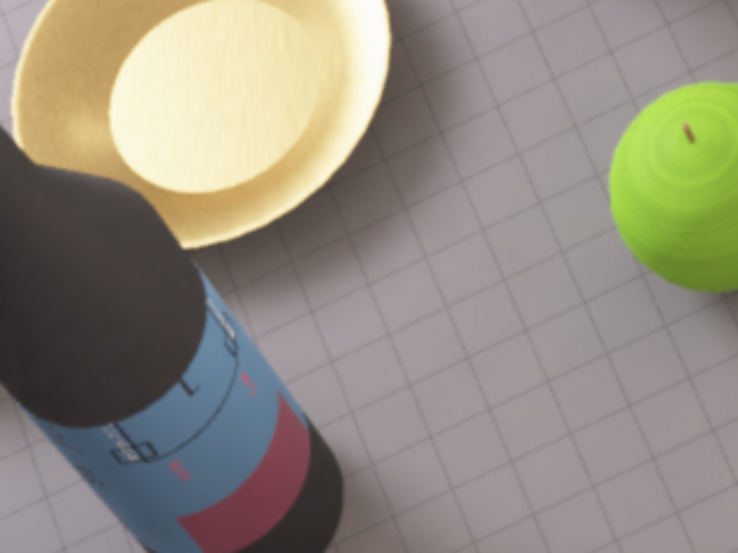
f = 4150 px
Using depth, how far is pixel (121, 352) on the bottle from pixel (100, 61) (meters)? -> 0.3 m.
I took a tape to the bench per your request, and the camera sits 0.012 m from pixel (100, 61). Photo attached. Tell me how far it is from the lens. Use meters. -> 0.012 m can't be right. It looks like about 1.62 m.
